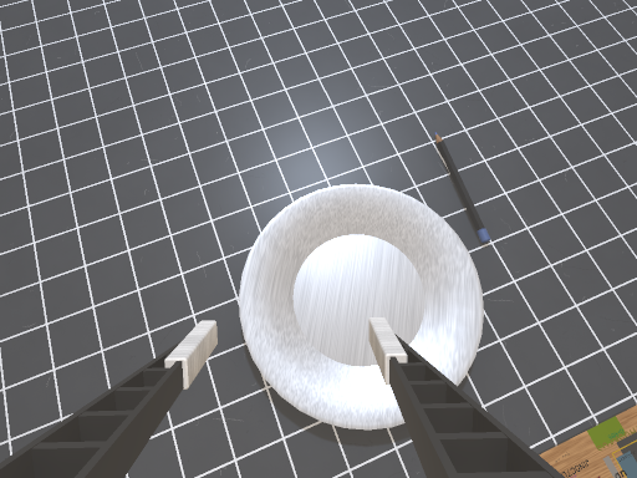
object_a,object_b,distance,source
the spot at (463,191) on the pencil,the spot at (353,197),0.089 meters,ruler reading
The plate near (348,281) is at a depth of 0.257 meters.
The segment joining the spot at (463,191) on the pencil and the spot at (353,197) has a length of 0.089 meters.
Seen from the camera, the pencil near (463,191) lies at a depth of 0.278 meters.
